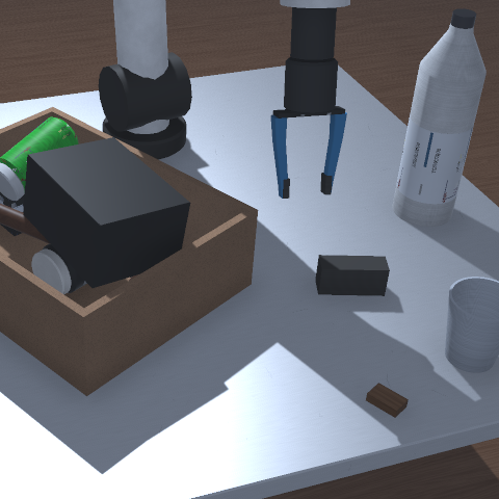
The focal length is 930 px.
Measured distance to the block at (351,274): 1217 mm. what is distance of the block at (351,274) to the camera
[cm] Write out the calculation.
Distance from the camera = 121.7 cm, as given
So the depth is 121.7 cm.
